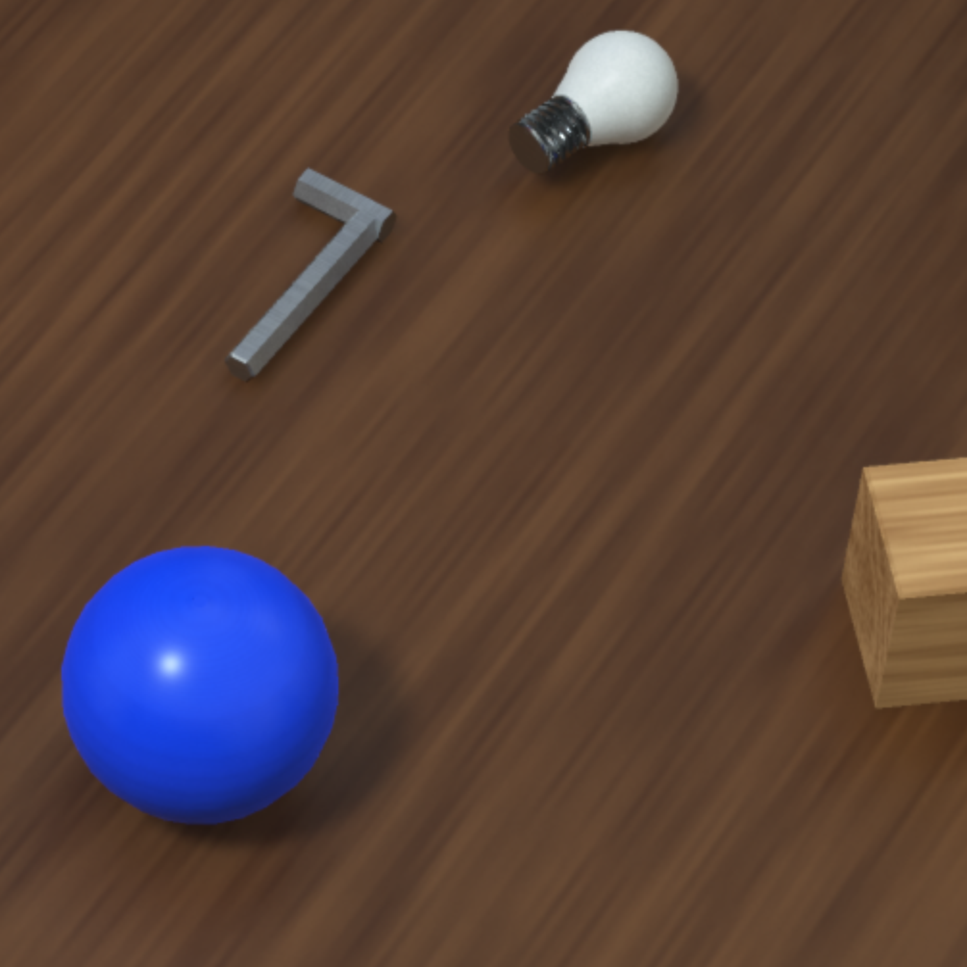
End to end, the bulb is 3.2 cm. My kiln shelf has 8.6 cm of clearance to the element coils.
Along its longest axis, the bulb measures 3.2 cm.
